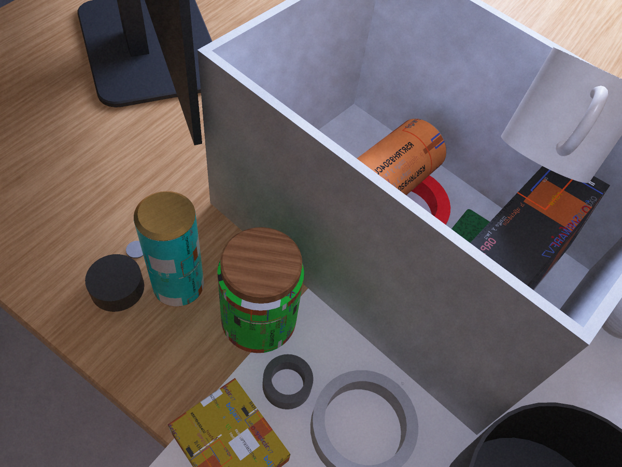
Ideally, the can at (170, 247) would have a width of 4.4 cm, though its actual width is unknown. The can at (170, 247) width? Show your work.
Depth ≈ 52.7 cm
Endpoints: (143, 256), (198, 241)
Size in the image = √((198 − 143)² + (256 − 241)²) = 57 px
Focal length ≈ 580 px
Physical size = depth × size in the image / focal length = 52.7 × 57 / 580 = 5.2 cm
